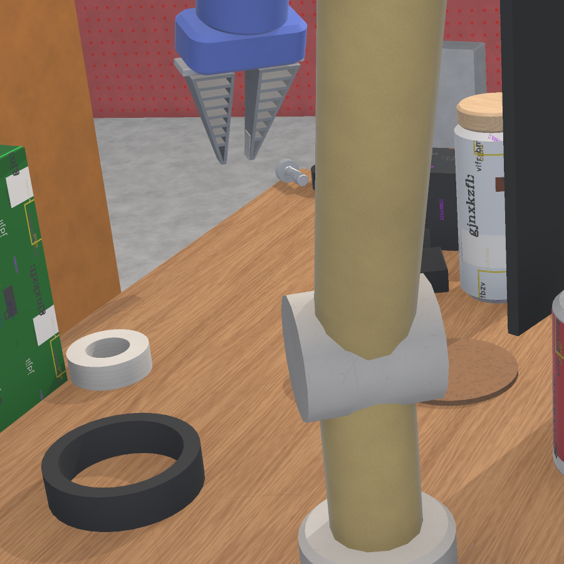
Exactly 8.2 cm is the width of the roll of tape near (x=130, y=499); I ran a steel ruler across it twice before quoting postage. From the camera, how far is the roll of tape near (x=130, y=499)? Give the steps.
Physical size = 8.2 cm (given)
Opposite edges: (45, 487), (201, 456)
Apparent size = √((201 − 45)² + (487 − 456)²) = 159 px
Focal length ≈ 1270 px
Depth = focal length × physical size ÷ apparent size = 1270 × 8.2 ÷ 159 = 65.5 cm
